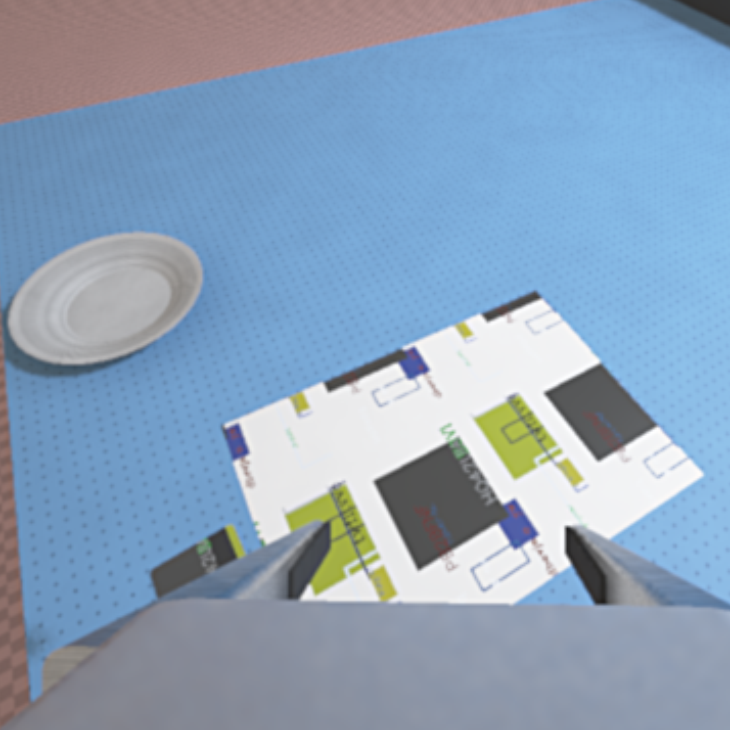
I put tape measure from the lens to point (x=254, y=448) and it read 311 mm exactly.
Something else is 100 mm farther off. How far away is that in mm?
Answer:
411 mm
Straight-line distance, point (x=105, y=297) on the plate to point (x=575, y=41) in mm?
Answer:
693 mm
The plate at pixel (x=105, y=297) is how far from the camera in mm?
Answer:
401 mm
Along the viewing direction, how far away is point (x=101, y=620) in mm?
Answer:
266 mm
